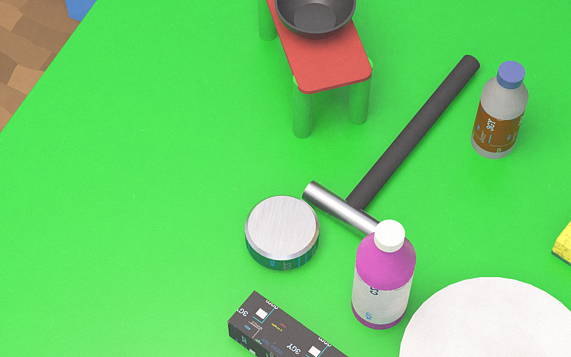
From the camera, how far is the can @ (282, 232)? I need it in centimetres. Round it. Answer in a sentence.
It's 128 cm away.

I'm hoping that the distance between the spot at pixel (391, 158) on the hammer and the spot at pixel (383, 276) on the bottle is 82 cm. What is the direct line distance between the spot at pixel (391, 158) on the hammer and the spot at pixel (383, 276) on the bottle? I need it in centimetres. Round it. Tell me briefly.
~23 cm

